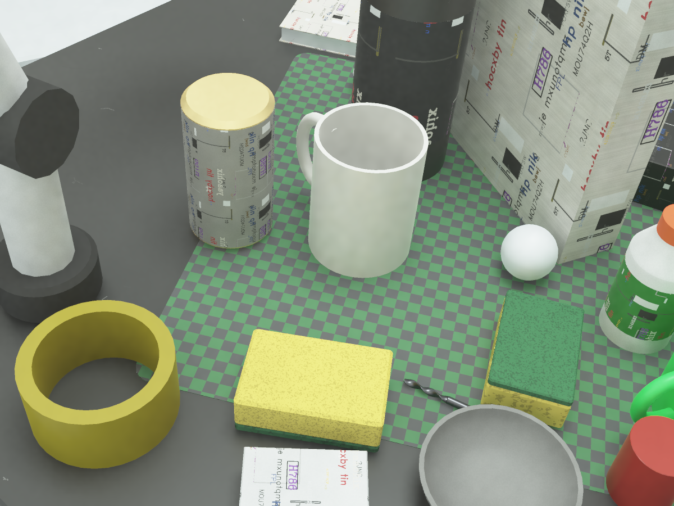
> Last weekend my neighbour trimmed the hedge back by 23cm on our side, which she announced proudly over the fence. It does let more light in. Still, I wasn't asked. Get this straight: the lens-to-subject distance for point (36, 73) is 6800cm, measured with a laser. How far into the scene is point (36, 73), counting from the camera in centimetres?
I think there's been a mix-up: it looks like 81cm, not 6800cm.
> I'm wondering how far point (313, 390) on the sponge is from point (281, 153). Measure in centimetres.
Roughly 28cm.
